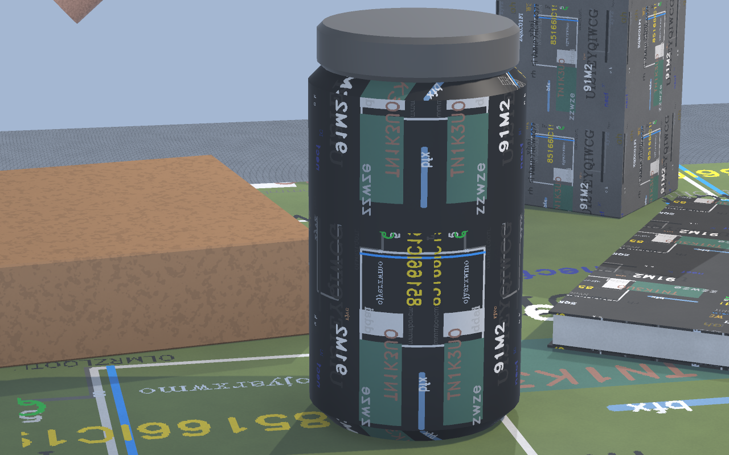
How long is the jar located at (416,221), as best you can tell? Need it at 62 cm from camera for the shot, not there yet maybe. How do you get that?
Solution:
Depth: about 69.2 cm
Opposite edges: (417, 7), (417, 441)
Apparent span = 441 - 7 = 434 px
Focal length: about 1990 px
Actual span = depth * apparent span / focal length = 69.2 * 434 / 1990 = 15.1 cm
